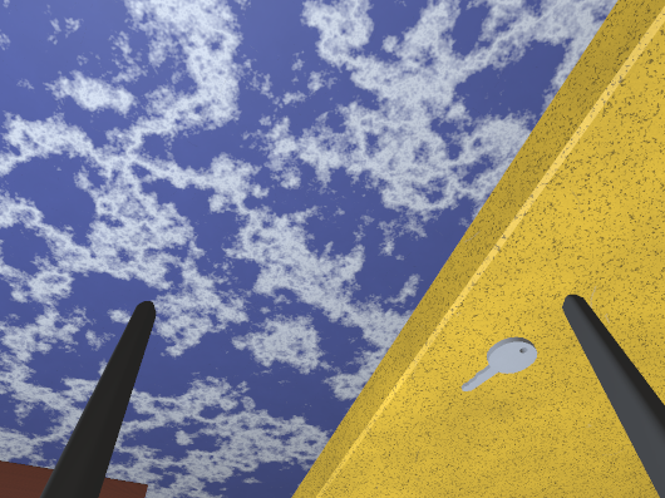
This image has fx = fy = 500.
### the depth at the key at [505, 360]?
Roughly 10.4 inches from the viewpoint.

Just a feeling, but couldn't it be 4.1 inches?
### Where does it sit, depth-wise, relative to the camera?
Roughly 10.4 inches from the viewpoint.

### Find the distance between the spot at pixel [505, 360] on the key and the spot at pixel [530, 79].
My estimate is 30.4 inches.

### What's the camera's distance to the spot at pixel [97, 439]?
Its depth is about 3.6 inches.

